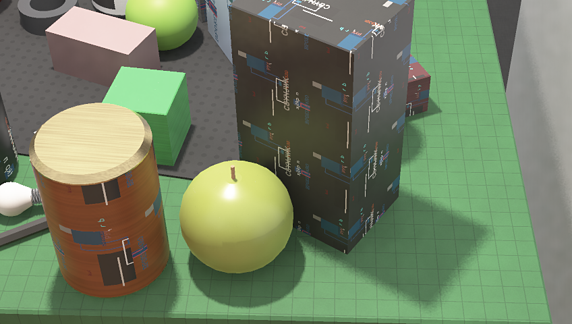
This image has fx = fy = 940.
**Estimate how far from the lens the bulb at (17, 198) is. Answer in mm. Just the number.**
657

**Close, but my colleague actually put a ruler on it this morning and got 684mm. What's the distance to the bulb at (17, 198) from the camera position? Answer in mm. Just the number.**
684

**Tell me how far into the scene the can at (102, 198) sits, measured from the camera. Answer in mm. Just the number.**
572

